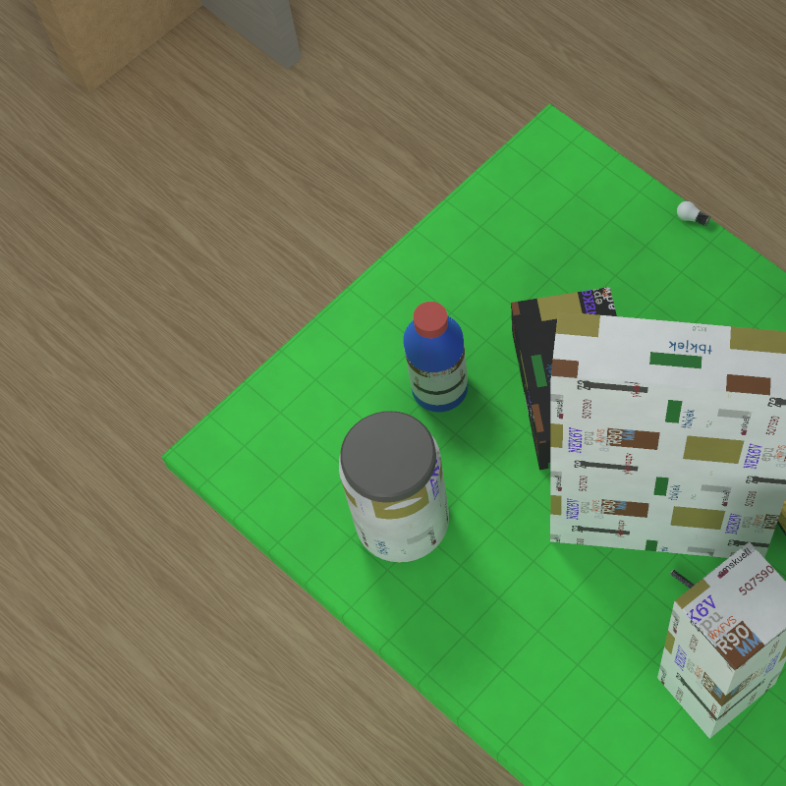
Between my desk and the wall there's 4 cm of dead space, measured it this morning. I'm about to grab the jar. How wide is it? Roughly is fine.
8 cm

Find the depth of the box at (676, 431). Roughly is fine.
116 cm

